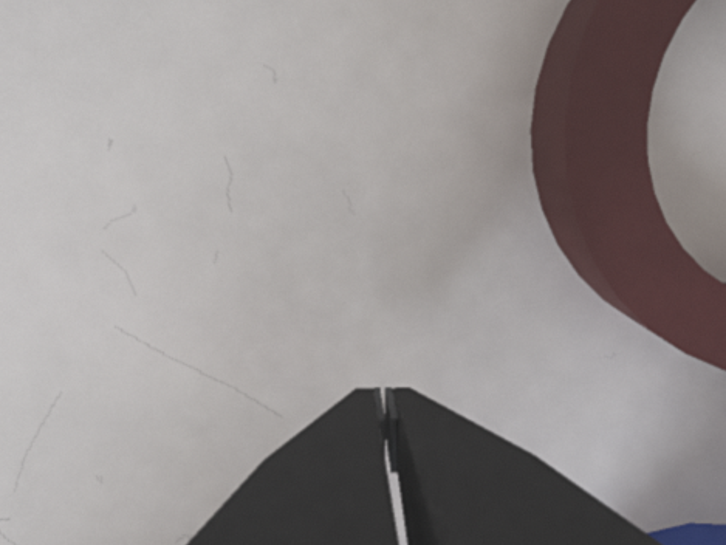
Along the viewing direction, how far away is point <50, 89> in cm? about 14.1 centimeters
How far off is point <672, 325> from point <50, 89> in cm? about 14.7 centimeters
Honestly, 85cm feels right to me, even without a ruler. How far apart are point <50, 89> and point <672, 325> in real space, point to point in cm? about 14.7 centimeters
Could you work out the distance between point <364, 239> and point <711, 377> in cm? about 9.4 centimeters
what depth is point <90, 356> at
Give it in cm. about 15.5 centimeters
